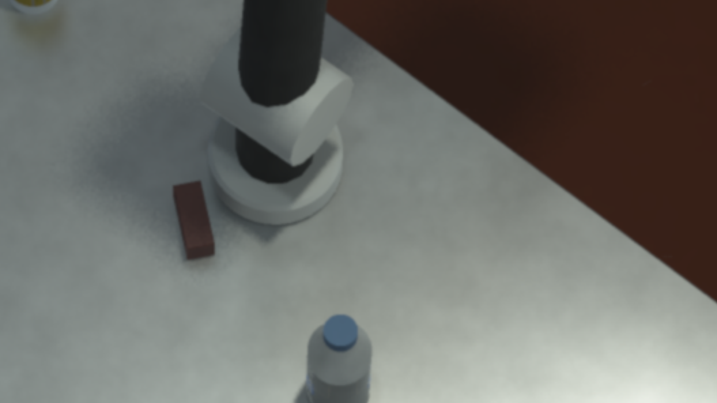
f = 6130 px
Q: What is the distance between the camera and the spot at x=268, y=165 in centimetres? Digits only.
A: 543
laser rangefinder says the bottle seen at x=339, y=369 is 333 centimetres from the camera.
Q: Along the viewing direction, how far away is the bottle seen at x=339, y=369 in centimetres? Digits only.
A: 333
